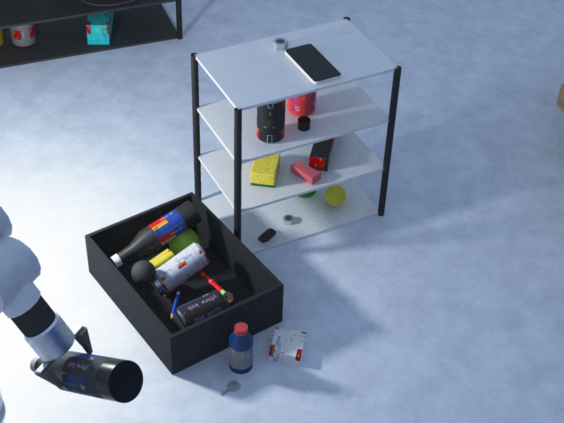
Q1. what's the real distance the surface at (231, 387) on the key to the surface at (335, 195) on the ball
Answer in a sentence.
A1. The segment joining the surface at (231, 387) on the key and the surface at (335, 195) on the ball has a length of 67 centimetres.

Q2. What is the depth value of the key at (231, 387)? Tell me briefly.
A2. The key at (231, 387) sits 238 centimetres from the camera.

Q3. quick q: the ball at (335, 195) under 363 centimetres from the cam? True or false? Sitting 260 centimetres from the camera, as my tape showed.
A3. True

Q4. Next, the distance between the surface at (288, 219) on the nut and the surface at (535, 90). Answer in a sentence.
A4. Going straight from the surface at (288, 219) on the nut to the surface at (535, 90) covers 92 centimetres.

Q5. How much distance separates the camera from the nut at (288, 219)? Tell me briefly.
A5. The depth at the nut at (288, 219) is 259 centimetres.

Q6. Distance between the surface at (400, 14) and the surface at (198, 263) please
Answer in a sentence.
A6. Measured point to point, the surface at (400, 14) and the surface at (198, 263) are 138 centimetres apart.

